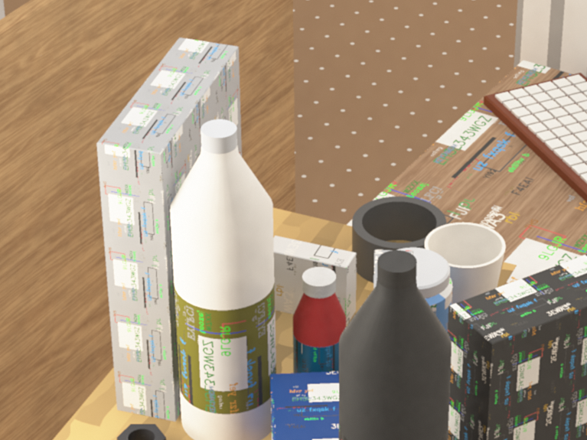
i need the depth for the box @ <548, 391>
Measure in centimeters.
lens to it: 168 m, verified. That 168 m doesn't fit this picture. I'd estimate 168 cm.
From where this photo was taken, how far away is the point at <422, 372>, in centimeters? approx. 155 cm
